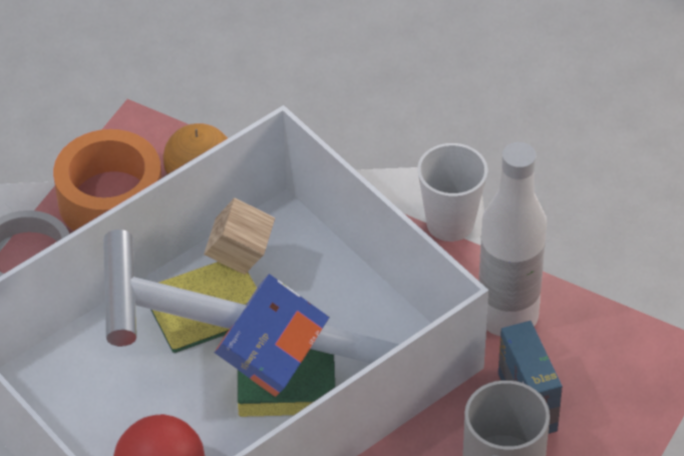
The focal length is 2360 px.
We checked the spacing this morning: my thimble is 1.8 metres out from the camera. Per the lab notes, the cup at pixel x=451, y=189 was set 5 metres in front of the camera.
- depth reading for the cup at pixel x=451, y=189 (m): 5
